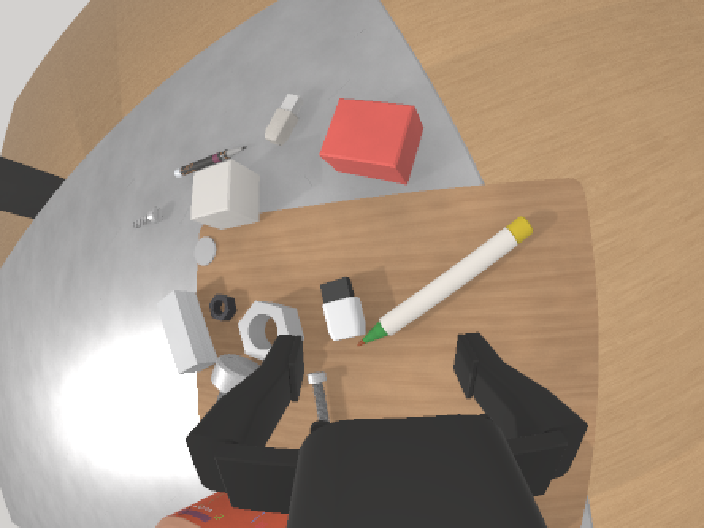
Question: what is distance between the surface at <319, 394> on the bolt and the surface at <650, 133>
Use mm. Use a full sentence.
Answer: The direct distance between the surface at <319, 394> on the bolt and the surface at <650, 133> works out to 1125 mm.

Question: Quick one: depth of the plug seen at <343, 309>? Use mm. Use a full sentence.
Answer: The distance between the lens and the plug seen at <343, 309> is 224 mm.

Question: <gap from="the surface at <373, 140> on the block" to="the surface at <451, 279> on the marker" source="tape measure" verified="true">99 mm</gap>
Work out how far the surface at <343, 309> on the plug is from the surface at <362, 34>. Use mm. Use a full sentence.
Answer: The vector from the surface at <343, 309> on the plug to the surface at <362, 34> has a length of 237 mm.

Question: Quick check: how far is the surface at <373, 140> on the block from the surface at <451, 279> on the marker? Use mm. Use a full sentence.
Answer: The straight-line distance between the surface at <373, 140> on the block and the surface at <451, 279> on the marker is 99 mm.

